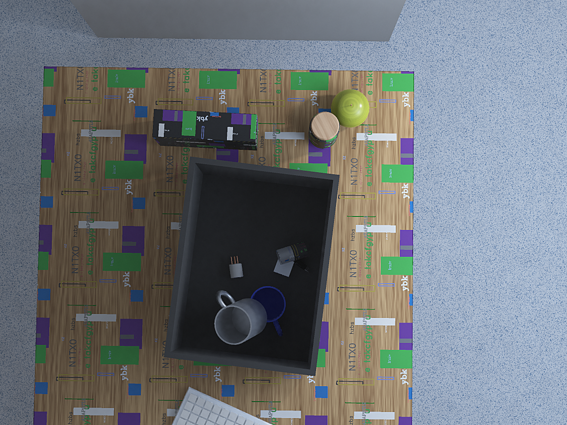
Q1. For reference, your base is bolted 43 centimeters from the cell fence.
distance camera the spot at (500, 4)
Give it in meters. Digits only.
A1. 3.16

